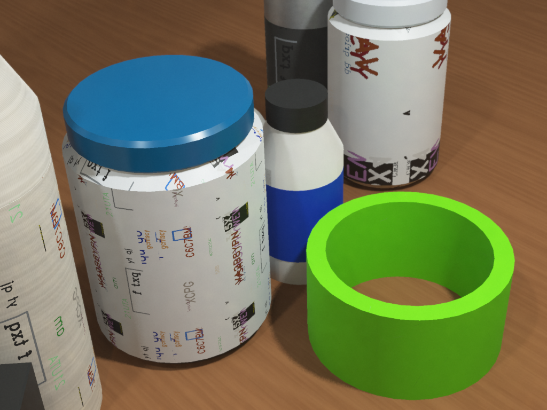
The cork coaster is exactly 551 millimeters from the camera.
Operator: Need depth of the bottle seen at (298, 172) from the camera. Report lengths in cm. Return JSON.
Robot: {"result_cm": 40.8}
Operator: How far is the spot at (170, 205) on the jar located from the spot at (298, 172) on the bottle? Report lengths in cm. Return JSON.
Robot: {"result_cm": 8.3}
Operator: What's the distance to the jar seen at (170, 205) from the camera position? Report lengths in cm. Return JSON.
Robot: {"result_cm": 34.6}
